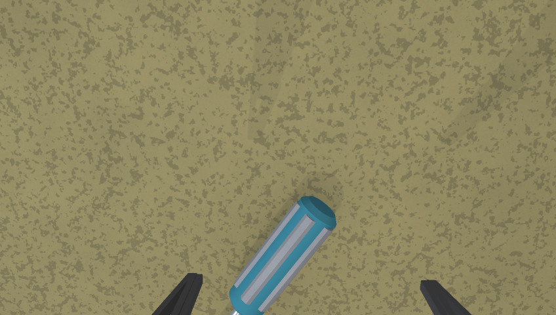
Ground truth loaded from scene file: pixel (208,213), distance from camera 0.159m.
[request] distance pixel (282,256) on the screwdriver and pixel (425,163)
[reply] 0.067m
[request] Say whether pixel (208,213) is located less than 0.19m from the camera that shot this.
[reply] Yes.
